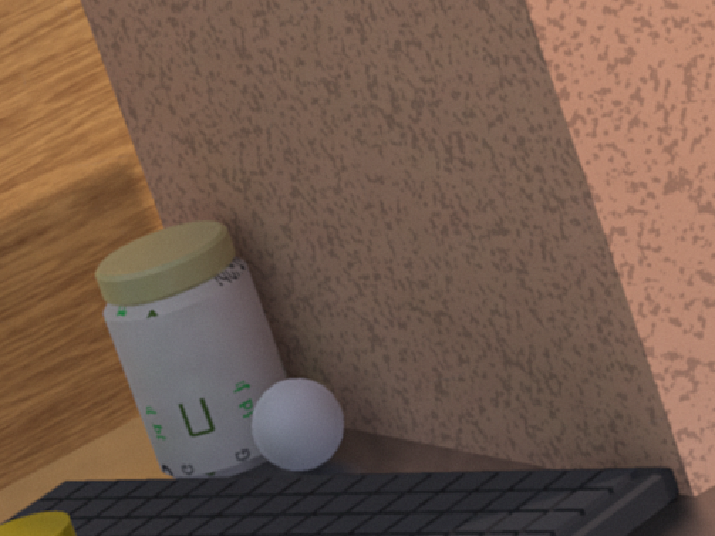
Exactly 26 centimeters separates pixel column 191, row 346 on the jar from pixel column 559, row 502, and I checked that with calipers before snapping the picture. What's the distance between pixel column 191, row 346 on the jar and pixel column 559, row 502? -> 26 centimeters.
